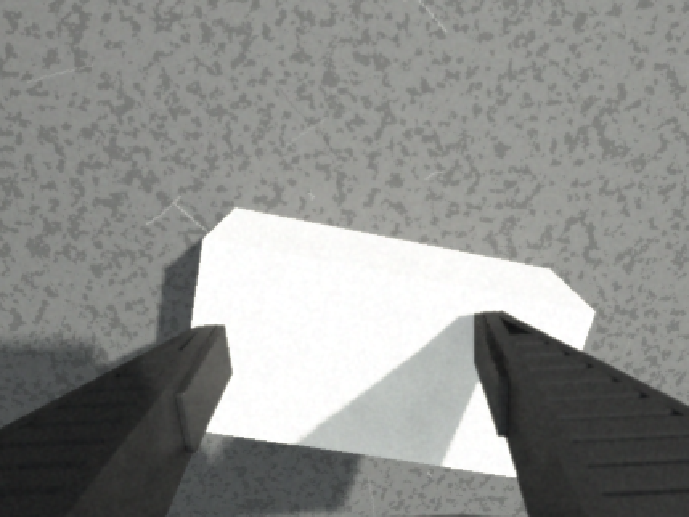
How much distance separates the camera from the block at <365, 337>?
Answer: 122 mm.
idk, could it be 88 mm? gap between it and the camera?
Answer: 122 mm.
